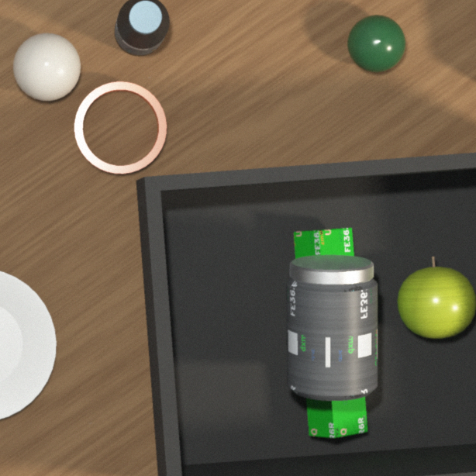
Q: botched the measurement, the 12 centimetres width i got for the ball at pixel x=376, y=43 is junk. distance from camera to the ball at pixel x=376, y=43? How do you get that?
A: Real size ≈ 5.5 cm
Opposite edges: (347, 43), (405, 43)
Size in pixels = 405 − 347 = 58 px
Focal length ≈ 1690 px
Depth = focal length × real size / size in pixels = 1690 × 5.5 / 58 = 160.3 cm
